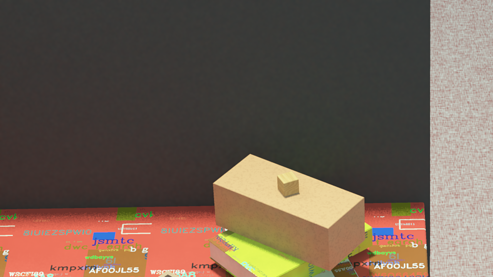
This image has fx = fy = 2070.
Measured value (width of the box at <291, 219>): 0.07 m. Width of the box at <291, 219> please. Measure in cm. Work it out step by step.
Real size = 7.0 cm (as stated)
There's nothing to calculate: the width is 7.0 cm.
